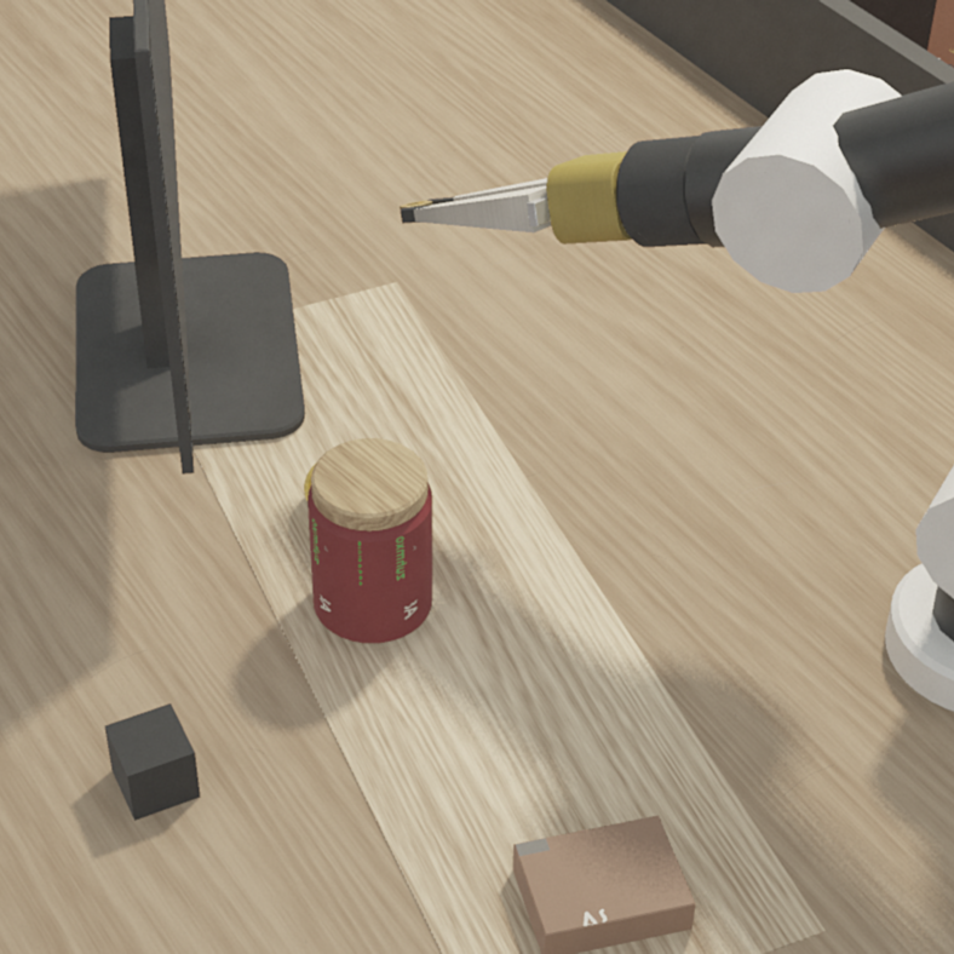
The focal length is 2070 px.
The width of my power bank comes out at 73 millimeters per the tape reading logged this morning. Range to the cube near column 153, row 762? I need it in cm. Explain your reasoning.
Physical size ≈ 4.9 cm
Opposite edges: (114, 775), (192, 747)
Size in pixels = √((192 − 114)² + (775 − 747)²) = 83 px
Depth = focal length × physical size ÷ size in pixels = 2070 × 4.9 ÷ 83 = 122.2 cm
